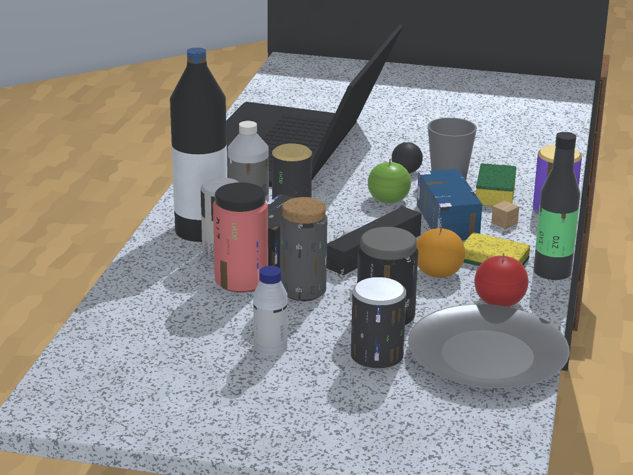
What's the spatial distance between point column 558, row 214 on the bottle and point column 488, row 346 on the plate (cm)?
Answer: approx. 26 cm
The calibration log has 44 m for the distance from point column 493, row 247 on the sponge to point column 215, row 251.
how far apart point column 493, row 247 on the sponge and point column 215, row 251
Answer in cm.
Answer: 44 m can't be right. It looks like about 44 cm.
